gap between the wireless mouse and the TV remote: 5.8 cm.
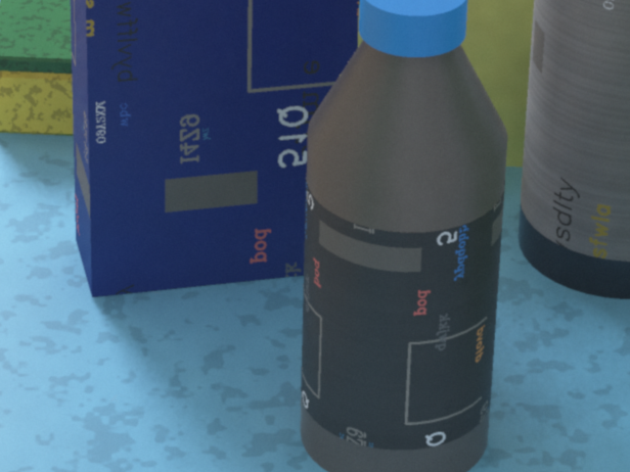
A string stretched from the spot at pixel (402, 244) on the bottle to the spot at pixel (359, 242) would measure 1.3 cm.
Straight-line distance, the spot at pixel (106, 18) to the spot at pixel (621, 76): 16.1 cm.
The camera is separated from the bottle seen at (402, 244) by 85 cm.
